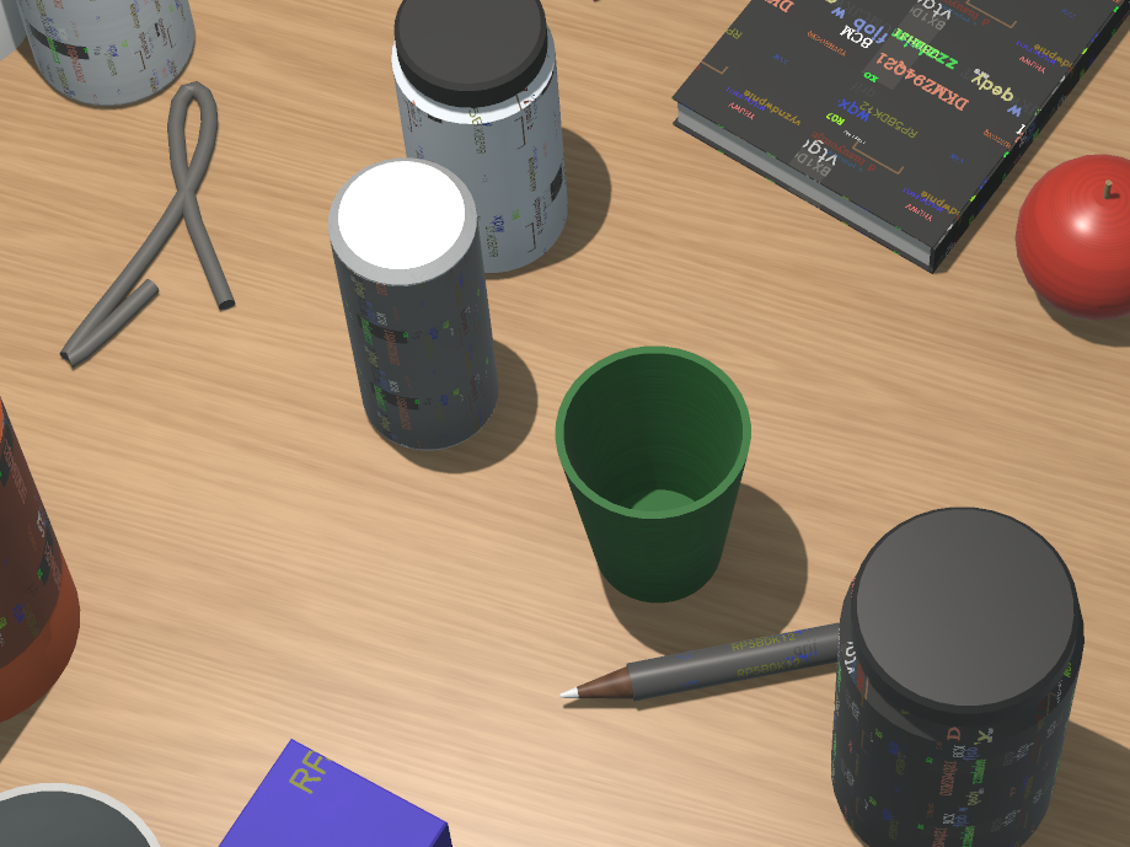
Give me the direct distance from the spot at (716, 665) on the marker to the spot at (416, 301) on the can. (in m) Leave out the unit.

0.177

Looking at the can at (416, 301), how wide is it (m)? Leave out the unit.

0.051

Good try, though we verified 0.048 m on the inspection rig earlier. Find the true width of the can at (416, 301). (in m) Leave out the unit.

0.048

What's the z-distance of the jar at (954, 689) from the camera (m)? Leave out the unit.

1.065

